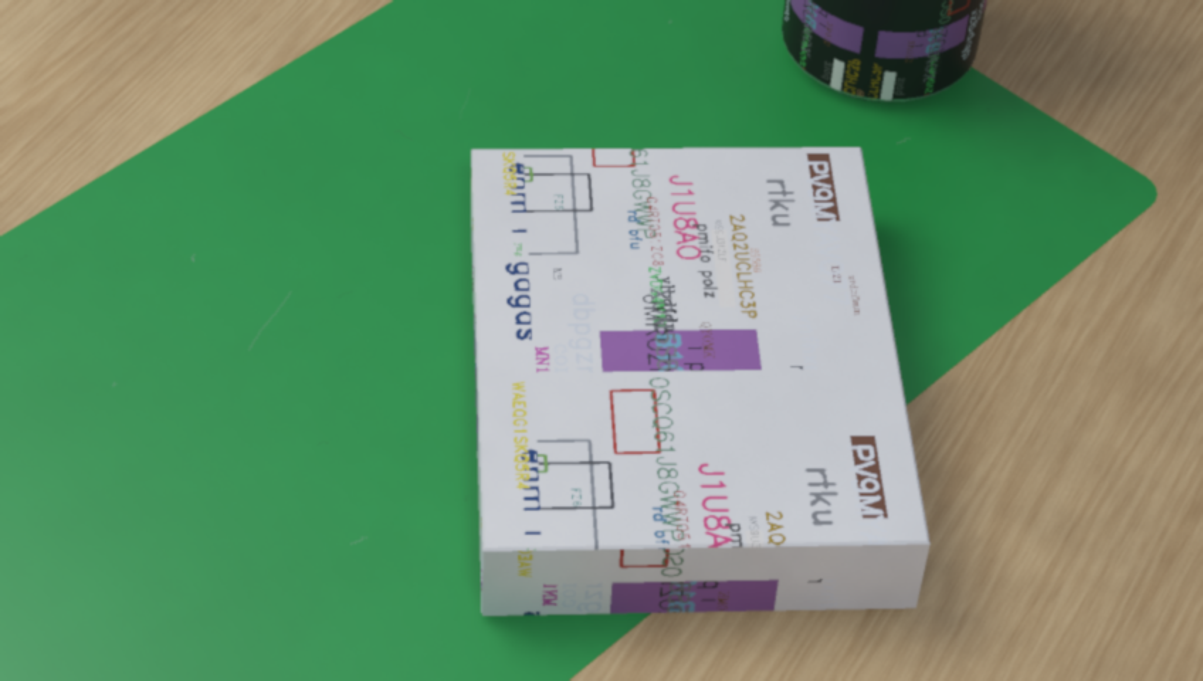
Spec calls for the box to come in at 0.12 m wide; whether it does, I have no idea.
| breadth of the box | 0.134 m |
